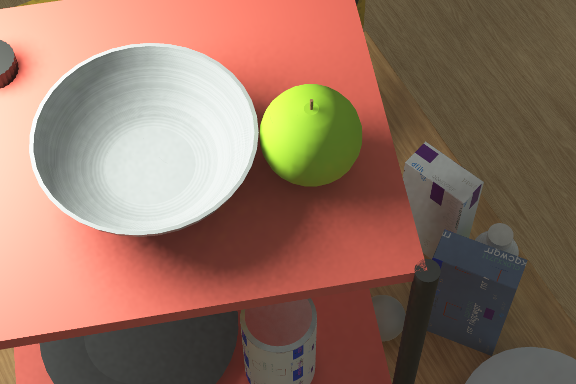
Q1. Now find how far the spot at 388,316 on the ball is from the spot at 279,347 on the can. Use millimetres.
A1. About 436 millimetres.

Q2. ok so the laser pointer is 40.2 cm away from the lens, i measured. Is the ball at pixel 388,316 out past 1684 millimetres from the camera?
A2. No

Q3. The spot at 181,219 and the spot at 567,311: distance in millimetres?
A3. 1454 millimetres

